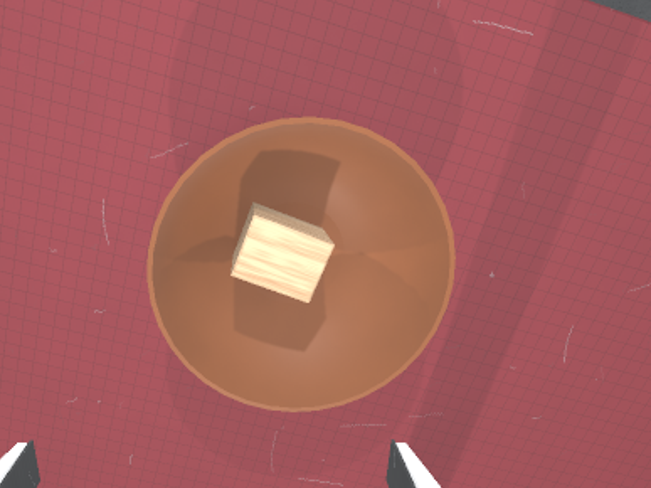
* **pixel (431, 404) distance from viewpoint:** 0.38 meters
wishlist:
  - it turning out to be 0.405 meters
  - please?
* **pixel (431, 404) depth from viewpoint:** 0.38 meters
